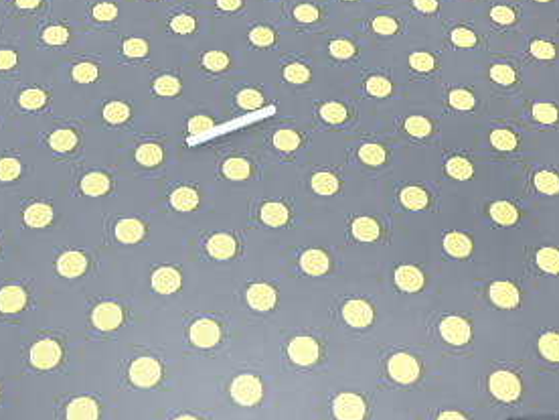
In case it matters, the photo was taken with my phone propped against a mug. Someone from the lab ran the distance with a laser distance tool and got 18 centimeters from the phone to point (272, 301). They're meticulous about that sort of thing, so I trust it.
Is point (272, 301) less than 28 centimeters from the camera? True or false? True
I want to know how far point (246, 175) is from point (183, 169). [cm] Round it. 2 centimeters
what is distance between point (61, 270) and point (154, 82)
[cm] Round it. 8 centimeters
